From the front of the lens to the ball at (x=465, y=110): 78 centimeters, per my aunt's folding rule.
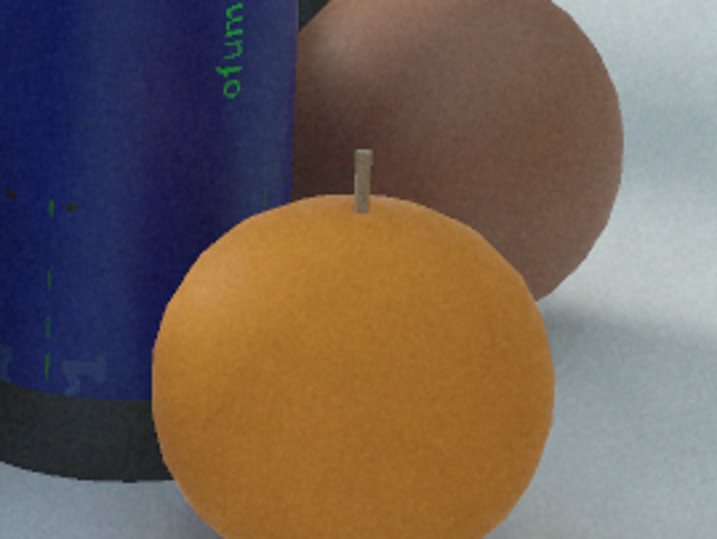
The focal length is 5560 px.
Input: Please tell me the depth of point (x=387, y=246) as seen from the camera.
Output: 70.2 centimeters
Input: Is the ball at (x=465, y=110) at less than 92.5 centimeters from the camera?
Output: Yep
